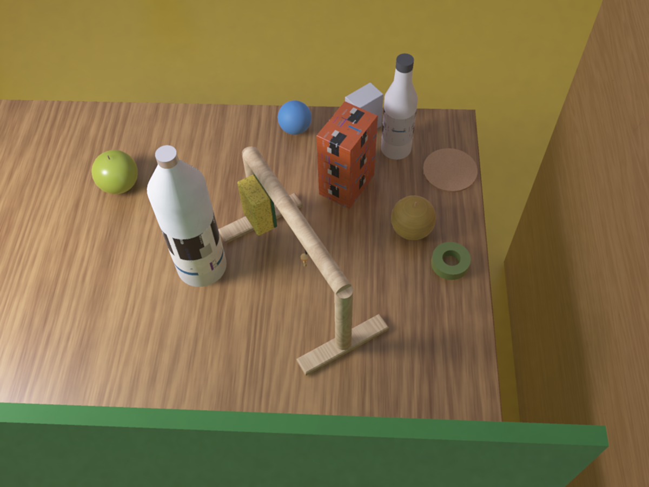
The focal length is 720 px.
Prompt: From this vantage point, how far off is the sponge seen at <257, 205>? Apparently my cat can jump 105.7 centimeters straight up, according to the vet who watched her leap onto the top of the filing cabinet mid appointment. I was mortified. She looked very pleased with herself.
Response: 115.1 centimeters

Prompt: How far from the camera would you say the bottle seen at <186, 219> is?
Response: 107.7 centimeters

